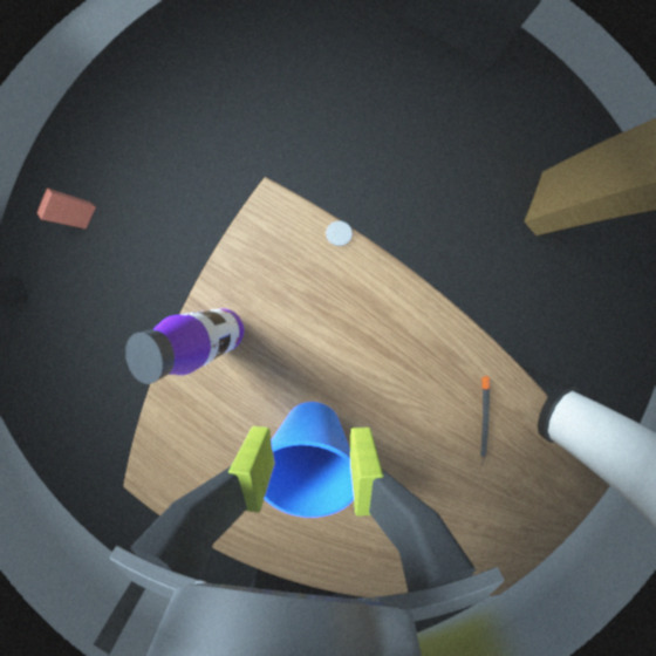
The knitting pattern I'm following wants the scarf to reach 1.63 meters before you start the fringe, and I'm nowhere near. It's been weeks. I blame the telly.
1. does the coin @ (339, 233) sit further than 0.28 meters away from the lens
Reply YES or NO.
NO
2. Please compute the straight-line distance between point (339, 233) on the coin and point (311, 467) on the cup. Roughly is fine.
About 0.23 meters apart.
